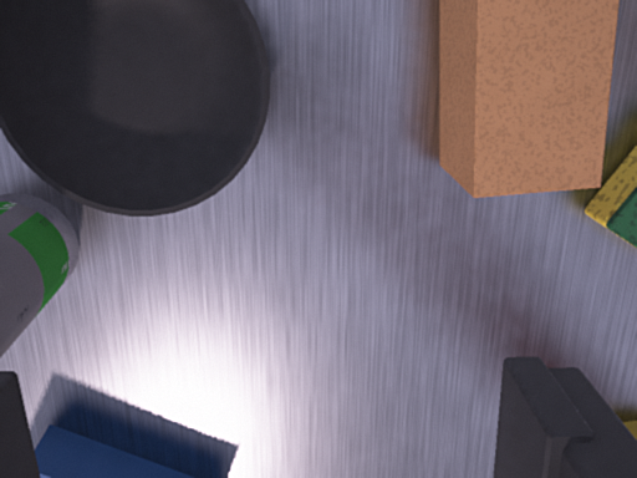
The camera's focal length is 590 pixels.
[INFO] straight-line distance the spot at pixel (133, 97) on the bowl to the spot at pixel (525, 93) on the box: 17.7 centimeters
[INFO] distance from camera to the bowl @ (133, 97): 28 centimeters
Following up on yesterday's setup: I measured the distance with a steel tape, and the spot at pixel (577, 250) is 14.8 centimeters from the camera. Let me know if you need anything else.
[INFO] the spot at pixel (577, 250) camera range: 14.8 centimeters
